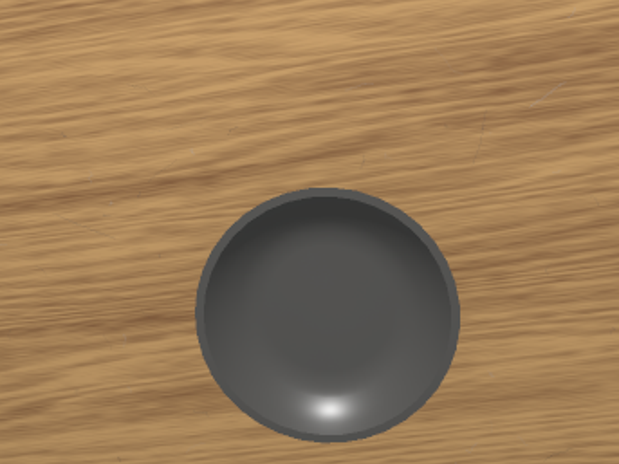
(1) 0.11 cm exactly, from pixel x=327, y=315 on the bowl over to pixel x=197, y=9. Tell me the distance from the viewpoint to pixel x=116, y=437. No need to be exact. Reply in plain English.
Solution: About 0.24 metres from the camera.
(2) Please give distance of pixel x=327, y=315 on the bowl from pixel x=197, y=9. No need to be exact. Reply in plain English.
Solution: It looks closer to 0.11 metres, so I'd double-check that 0.11 cm.
